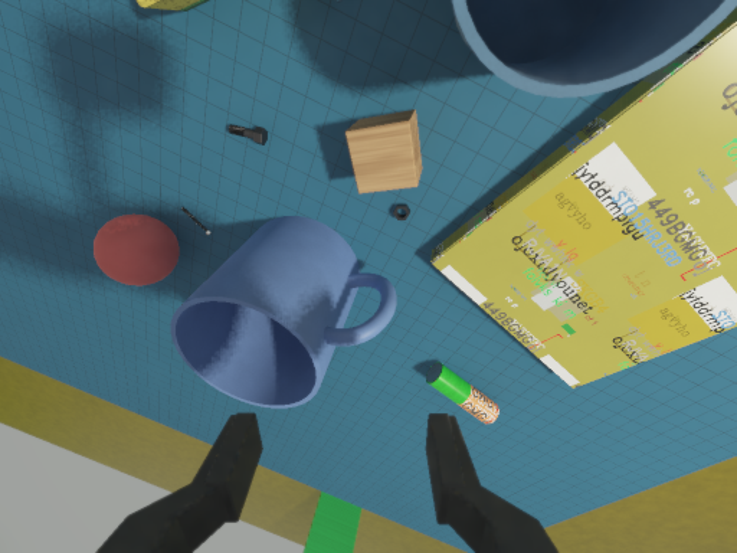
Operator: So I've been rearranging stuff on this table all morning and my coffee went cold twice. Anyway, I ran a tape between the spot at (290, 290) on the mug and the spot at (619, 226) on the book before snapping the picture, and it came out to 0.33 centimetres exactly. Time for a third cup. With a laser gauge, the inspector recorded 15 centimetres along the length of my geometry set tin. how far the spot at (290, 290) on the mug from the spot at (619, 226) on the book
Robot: About 18.4 centimetres, going by the photo. Is 0.33 centimetres a typo?
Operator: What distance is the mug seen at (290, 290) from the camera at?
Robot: 18.5 centimetres
